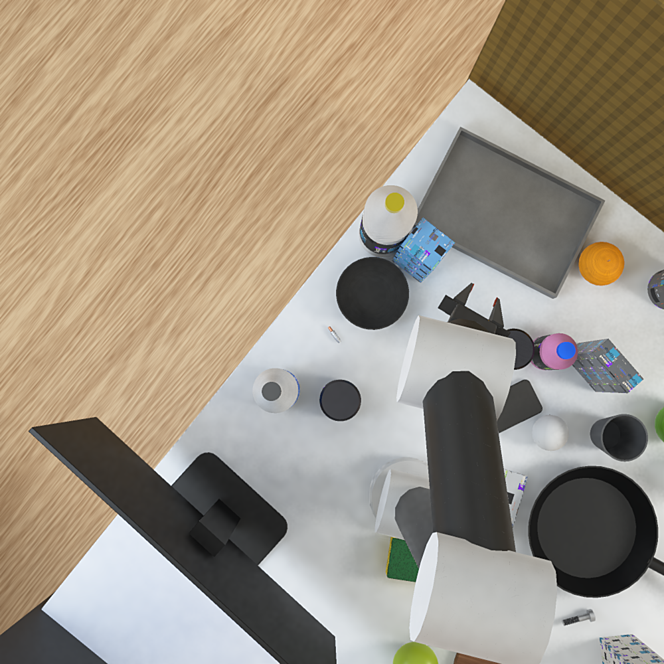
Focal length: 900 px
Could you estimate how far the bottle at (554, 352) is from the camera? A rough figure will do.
157 centimetres
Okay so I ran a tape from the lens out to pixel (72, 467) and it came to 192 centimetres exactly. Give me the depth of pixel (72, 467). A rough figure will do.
192 centimetres
